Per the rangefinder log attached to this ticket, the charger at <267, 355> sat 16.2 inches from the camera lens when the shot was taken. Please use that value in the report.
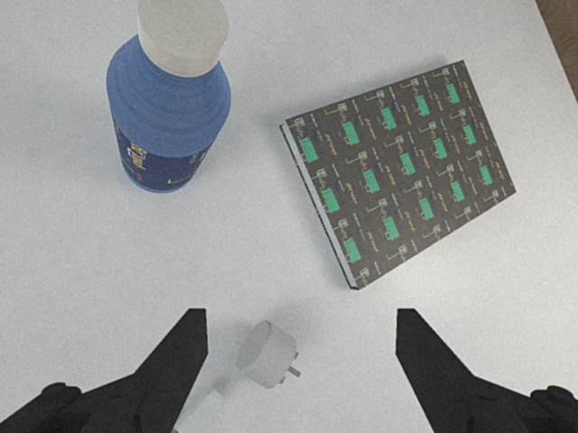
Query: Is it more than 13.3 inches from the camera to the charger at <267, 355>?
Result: Yes.
